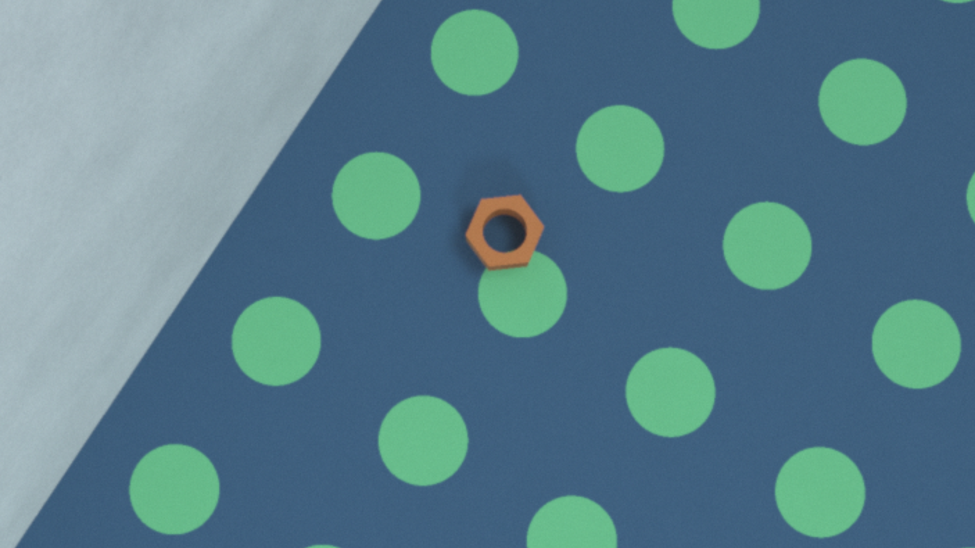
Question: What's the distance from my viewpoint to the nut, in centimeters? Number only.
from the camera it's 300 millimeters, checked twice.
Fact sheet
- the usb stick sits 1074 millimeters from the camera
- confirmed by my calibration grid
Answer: 30

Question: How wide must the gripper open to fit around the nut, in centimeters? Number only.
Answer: 1.3

